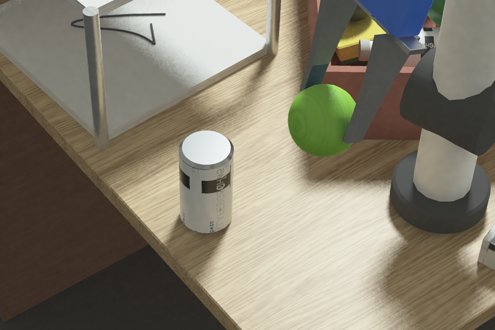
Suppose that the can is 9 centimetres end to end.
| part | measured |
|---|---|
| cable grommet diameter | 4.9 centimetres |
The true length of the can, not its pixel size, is 9 centimetres.
